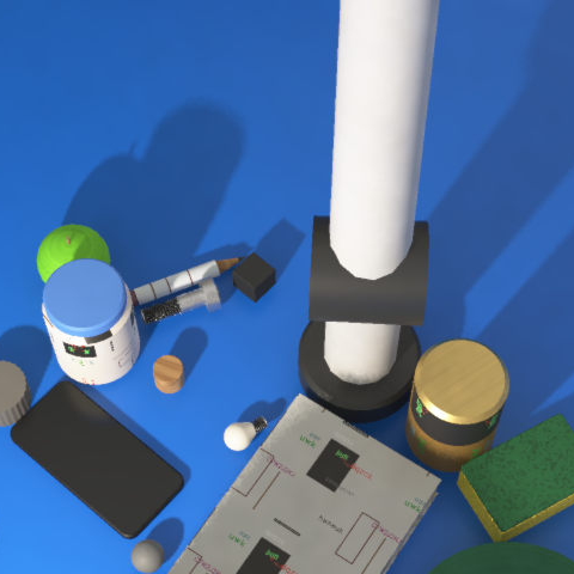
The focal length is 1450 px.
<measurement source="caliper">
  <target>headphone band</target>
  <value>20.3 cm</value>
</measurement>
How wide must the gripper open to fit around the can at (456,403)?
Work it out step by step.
Depth ≈ 112.4 cm
Edge pixels: (411, 391), (499, 419)
Span in the image = √((499 - 411)² + (419 - 391)²) = 92 px
True span = depth × span in the image / focal length = 112.4 × 92 / 1450 = 7.1 cm
